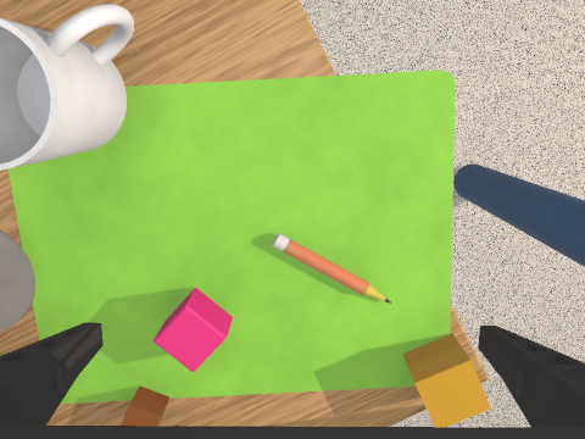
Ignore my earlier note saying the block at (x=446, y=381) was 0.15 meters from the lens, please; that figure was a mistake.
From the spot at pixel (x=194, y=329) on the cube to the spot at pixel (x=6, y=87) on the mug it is 0.19 meters.
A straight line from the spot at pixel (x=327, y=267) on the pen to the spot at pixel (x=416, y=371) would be 0.1 meters long.
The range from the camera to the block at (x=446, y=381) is 0.33 meters.
